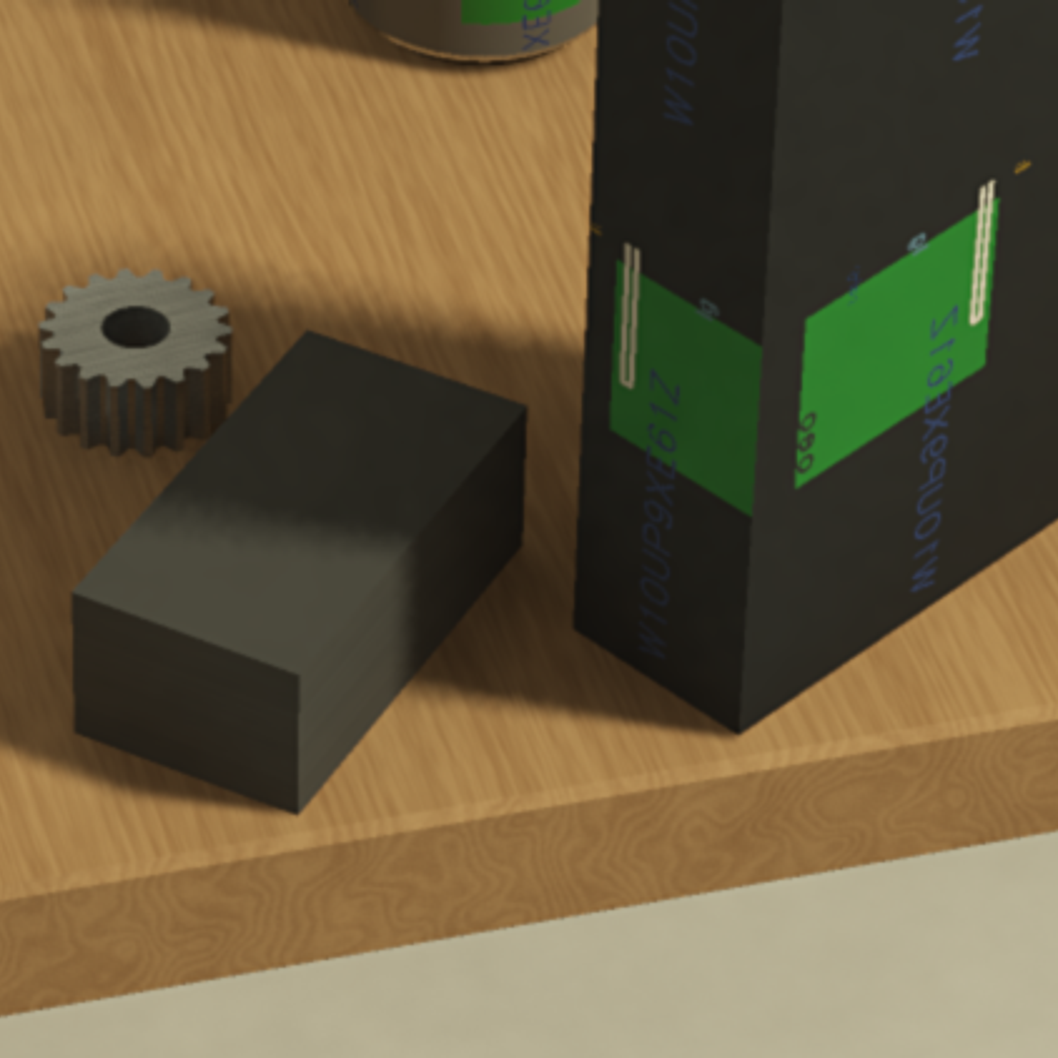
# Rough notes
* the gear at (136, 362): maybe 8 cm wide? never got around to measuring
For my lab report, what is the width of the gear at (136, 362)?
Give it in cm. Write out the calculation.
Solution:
Depth ~ 128.7 cm
Endpoints: (41, 363), (231, 363)
Apparent size = 231 - 41 = 190 px
Focal length ~ 7300 px
Actual size = depth * apparent size / focal length = 128.7 * 190 / 7300 = 3.3 cm
